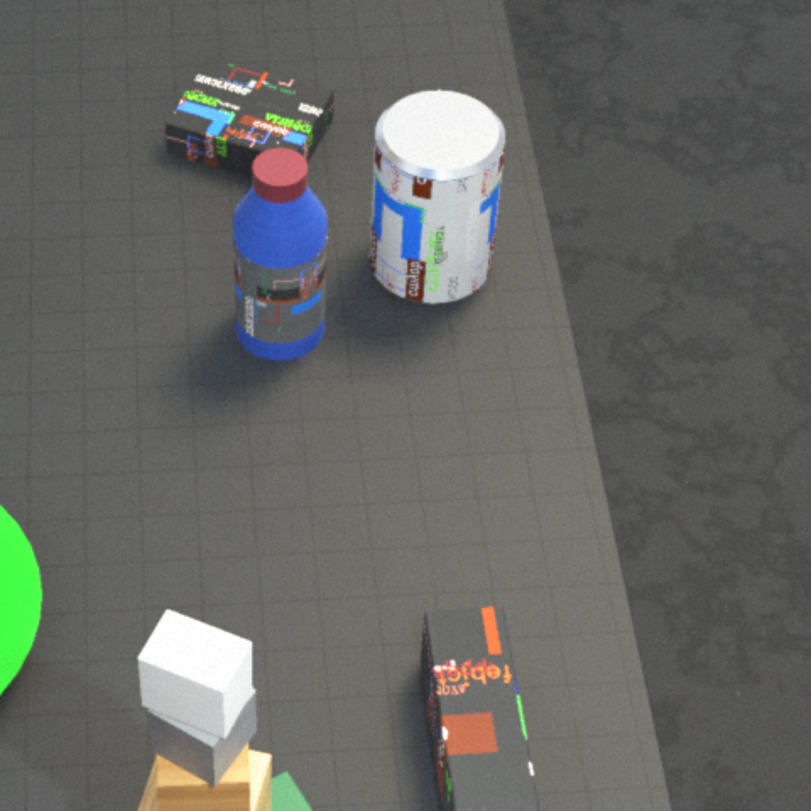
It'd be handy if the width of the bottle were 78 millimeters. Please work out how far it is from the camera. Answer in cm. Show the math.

True size: about 5.1 cm
Edges: (234, 254), (325, 254)
Size in the image = 325 - 234 = 91 px
Focal length: about 2120 px
Depth = focal length * true size / size in the image = 2120 * 5.1 / 91 = 118.8 cm
